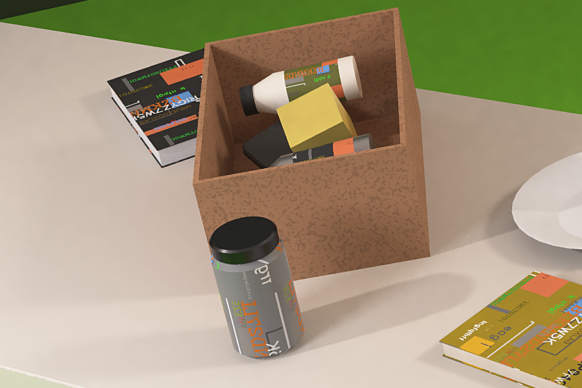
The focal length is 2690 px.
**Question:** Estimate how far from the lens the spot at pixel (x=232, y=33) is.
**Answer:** ~487 centimeters.

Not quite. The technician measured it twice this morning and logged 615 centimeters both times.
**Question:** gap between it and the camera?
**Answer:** 615 centimeters.

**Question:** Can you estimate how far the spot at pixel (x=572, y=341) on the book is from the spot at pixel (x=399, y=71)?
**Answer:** ~51 centimeters.

